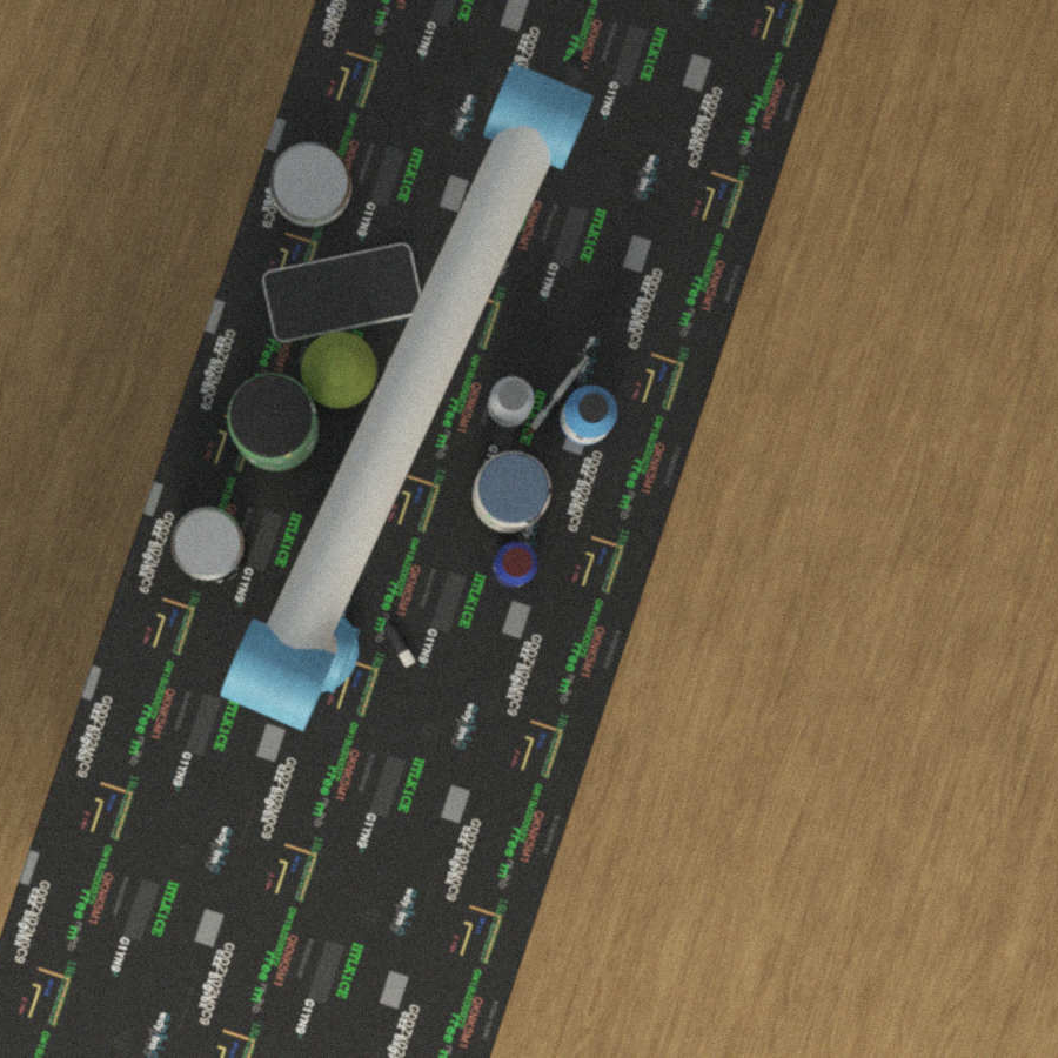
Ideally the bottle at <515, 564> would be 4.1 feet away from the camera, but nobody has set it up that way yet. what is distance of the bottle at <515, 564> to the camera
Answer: About 10.9 feet.
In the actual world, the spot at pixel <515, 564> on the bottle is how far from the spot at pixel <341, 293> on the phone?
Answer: About 1.2 feet.
